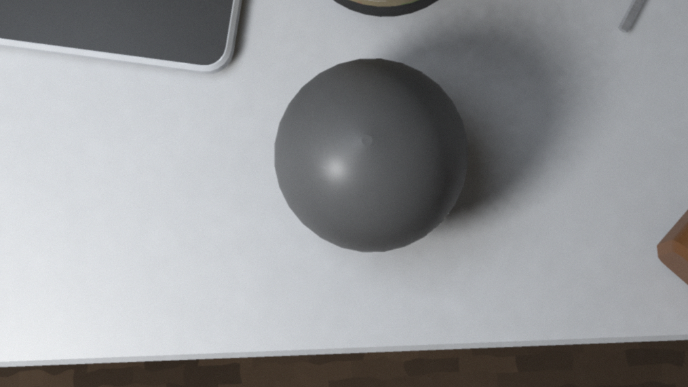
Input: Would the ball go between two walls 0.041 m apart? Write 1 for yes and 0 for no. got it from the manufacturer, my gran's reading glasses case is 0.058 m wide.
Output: 0.
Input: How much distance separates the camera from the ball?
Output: 0.377 m.
